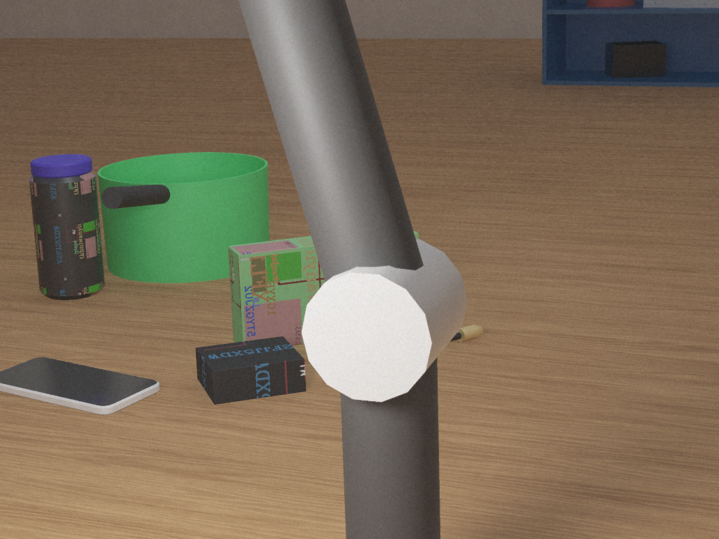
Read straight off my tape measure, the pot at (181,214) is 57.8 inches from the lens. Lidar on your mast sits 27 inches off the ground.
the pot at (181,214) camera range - 57.8 inches.
